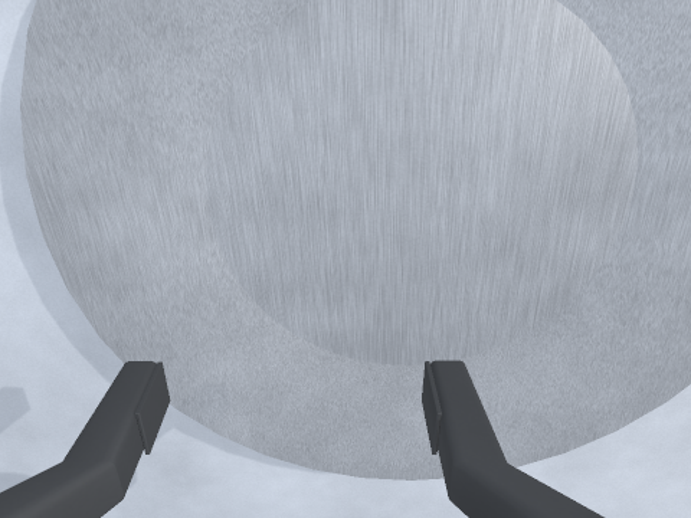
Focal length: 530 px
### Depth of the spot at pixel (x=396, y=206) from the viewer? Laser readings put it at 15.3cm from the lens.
Using the given value, 15.3cm.

